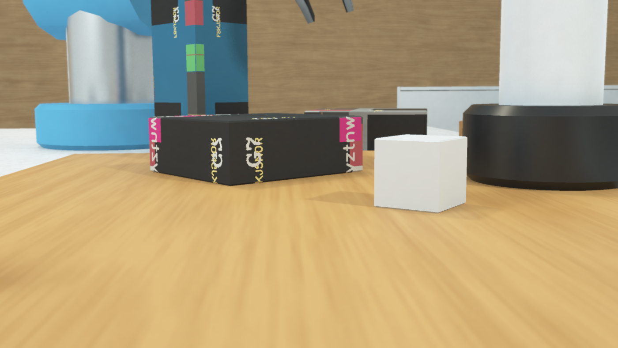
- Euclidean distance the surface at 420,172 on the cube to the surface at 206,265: 9.6 centimeters
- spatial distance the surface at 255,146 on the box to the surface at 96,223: 10.3 centimeters
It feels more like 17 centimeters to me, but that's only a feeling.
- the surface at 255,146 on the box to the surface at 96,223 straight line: 10.3 centimeters
